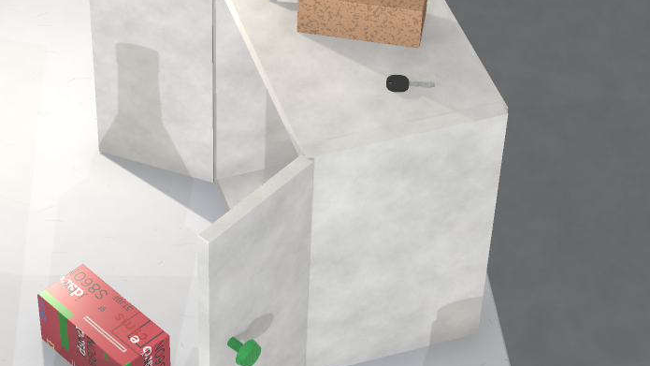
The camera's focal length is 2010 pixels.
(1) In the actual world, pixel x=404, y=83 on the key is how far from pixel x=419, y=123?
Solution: 0.05 m
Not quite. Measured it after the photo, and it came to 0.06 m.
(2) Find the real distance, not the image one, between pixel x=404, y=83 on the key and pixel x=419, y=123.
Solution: 0.06 m
